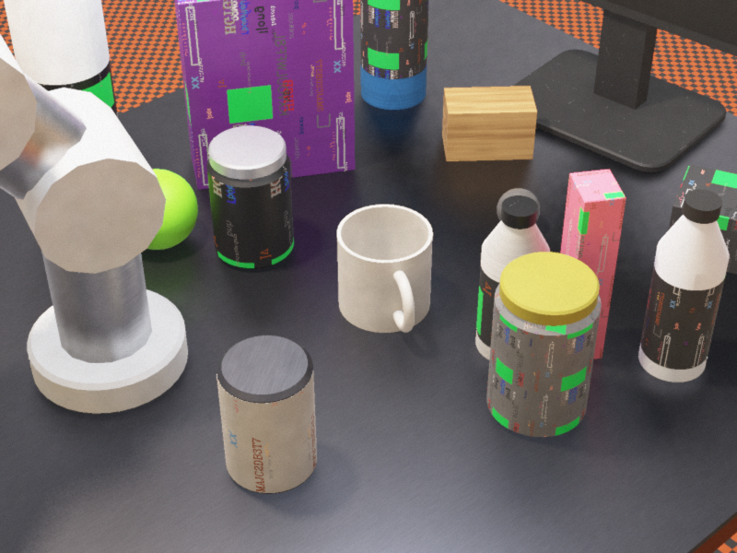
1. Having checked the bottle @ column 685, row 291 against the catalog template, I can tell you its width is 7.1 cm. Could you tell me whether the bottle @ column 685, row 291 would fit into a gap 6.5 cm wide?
No
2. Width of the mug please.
About 10.2 cm
